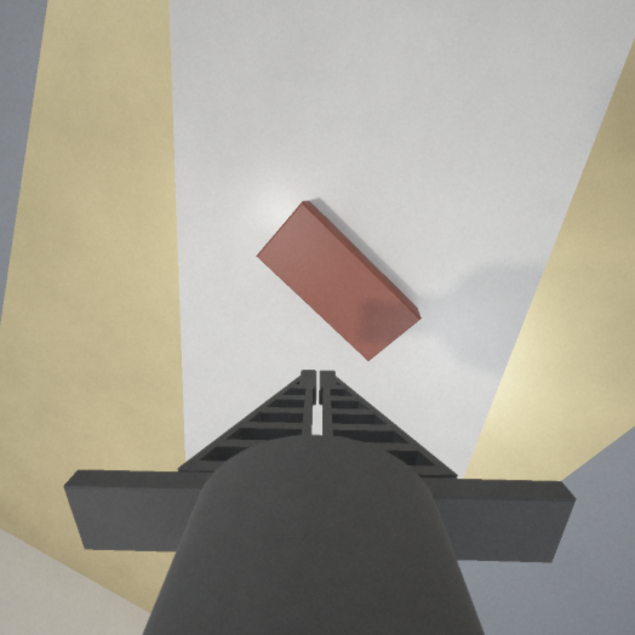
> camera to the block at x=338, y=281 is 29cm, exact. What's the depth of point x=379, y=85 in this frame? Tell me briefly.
25.8cm.
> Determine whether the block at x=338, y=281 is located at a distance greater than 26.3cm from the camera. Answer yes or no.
yes
